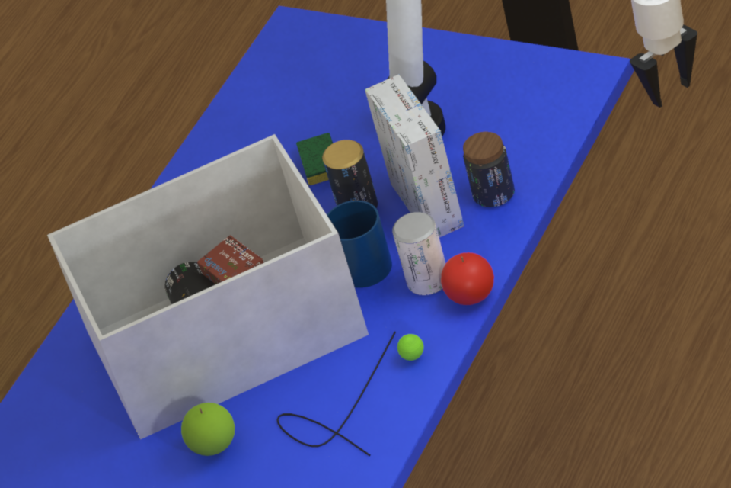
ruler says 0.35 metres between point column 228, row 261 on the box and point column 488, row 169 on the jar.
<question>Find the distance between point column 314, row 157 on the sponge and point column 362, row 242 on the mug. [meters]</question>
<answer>0.25 metres</answer>
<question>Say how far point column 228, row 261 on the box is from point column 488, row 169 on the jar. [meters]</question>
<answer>0.35 metres</answer>
